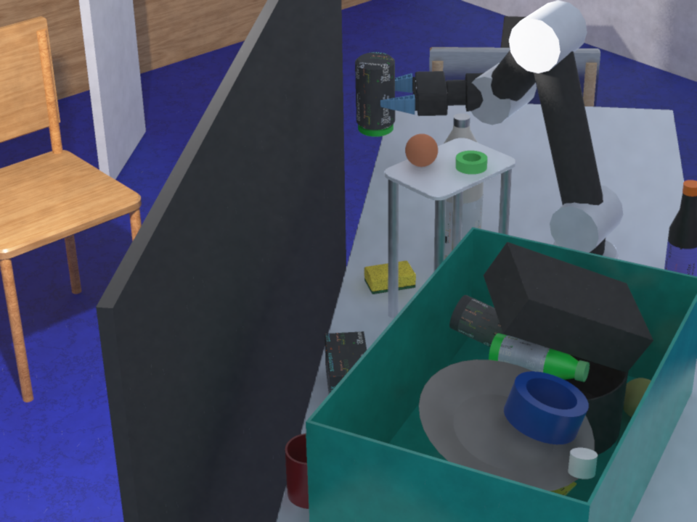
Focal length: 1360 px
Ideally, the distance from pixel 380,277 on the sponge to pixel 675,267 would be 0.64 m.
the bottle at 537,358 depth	2.04 m
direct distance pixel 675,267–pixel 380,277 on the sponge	0.54 m
